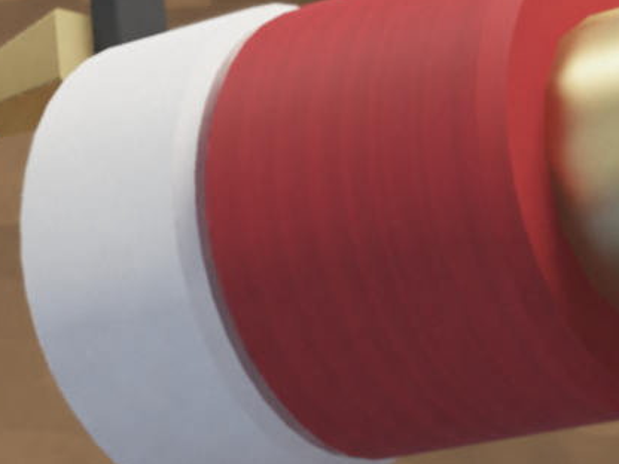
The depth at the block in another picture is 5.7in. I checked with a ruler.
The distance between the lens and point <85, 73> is 17.3in.
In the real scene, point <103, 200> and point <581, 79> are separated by 3in, point to point.
